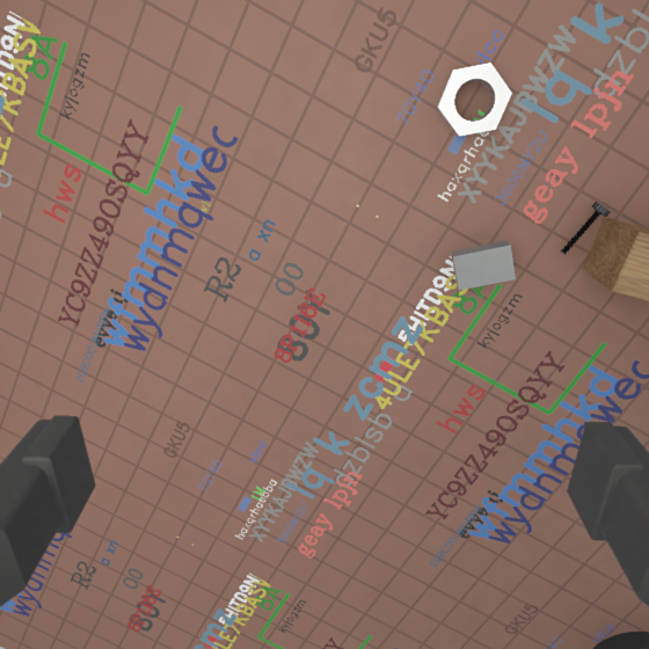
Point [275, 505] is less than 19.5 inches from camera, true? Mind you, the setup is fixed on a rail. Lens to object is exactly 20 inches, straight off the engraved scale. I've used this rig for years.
no
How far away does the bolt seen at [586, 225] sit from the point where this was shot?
15.1 inches
